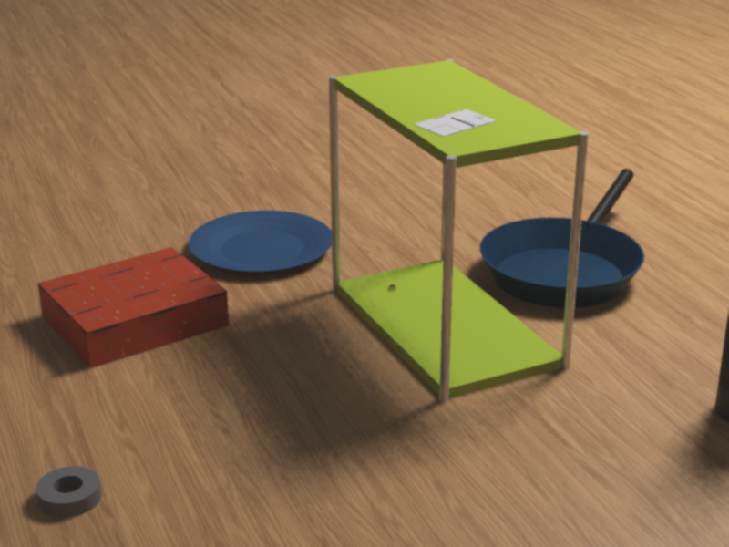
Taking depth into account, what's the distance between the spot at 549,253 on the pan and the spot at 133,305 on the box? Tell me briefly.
approx 2.1 ft

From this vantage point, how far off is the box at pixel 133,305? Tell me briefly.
The camera is 5.5 ft from the box at pixel 133,305.

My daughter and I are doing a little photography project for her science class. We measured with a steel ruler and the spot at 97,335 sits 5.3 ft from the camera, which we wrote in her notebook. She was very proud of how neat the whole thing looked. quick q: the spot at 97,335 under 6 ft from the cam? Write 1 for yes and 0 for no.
1

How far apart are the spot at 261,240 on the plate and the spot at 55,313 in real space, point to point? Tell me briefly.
It comes to 1.3 ft.

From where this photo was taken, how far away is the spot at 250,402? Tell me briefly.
Depth: 5.1 ft.

